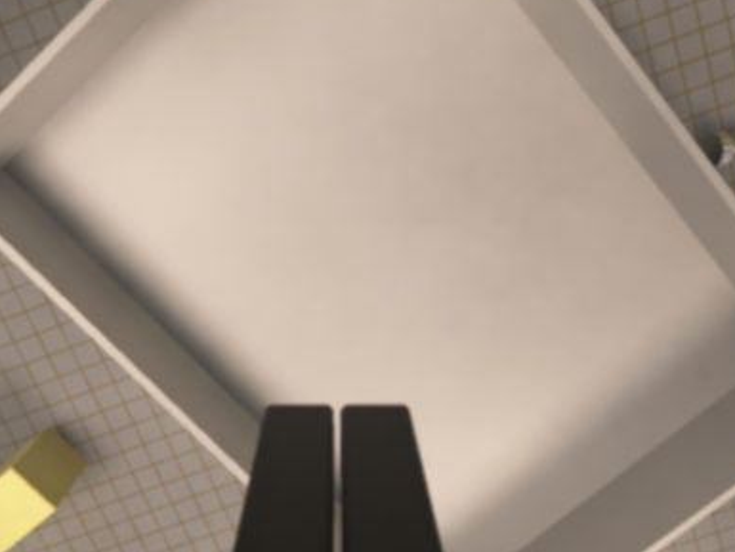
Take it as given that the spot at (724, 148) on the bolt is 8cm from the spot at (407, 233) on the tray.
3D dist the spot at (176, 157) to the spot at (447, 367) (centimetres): 9
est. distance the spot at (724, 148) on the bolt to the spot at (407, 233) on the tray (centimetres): 8
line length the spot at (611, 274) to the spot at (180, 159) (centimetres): 12
